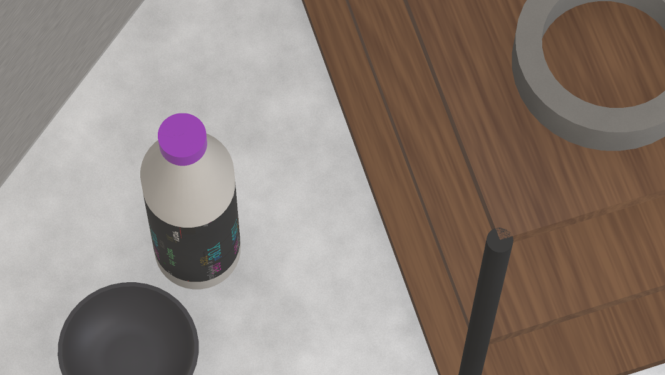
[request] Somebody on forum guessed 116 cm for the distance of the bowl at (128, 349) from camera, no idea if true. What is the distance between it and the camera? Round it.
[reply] about 145 cm
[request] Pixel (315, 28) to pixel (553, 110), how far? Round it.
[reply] about 45 cm
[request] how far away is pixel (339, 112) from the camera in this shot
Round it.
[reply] about 153 cm
